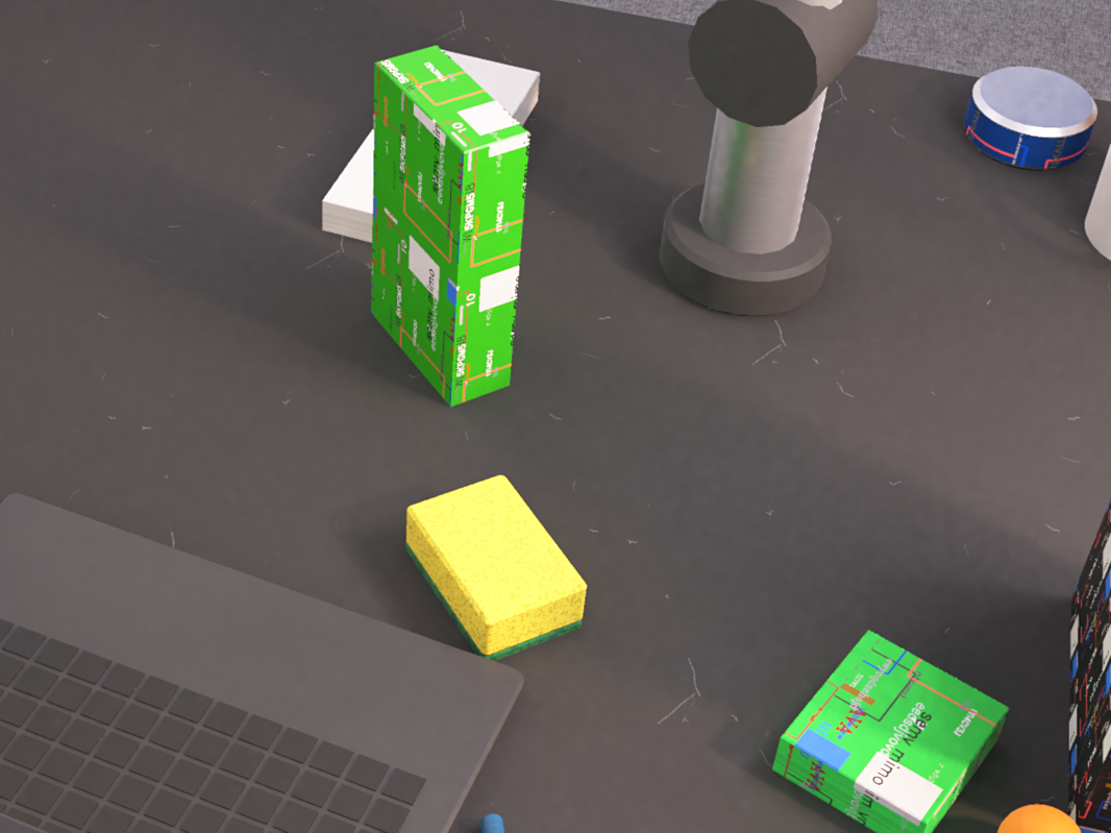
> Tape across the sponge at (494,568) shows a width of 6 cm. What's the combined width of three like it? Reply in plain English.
That comes to 18 cm.
